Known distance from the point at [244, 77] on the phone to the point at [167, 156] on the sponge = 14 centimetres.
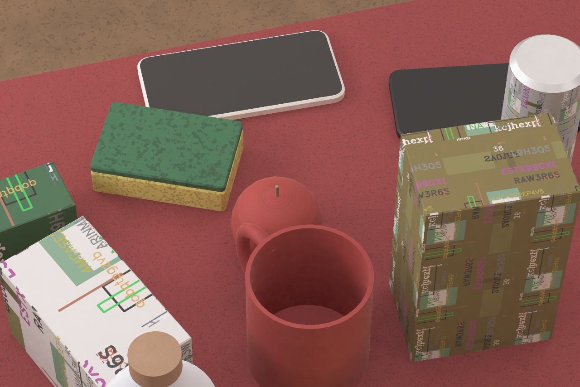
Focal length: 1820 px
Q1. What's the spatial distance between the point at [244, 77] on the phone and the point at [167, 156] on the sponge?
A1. 14 centimetres

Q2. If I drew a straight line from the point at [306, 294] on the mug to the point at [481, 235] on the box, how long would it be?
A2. 20.4 centimetres

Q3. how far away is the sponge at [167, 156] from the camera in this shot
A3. 163.4 centimetres

